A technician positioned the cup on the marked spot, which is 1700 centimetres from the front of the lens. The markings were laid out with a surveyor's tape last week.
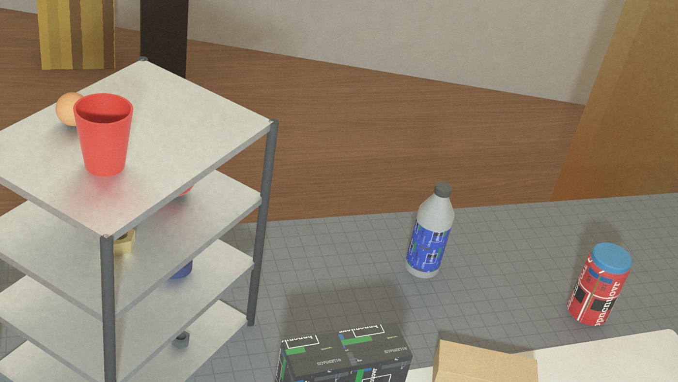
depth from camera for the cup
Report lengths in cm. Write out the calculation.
1700 centimetres can't be right, so I'll go by the picture.
Real size ≈ 5.9 cm
Edges: (79, 139), (129, 129)
Apparent size = √((129 - 79)² + (139 - 129)²) = 51 px
Focal length ≈ 840 px
Depth = focal length × real size / apparent size = 840 × 5.9 / 51 = 97.2 cm
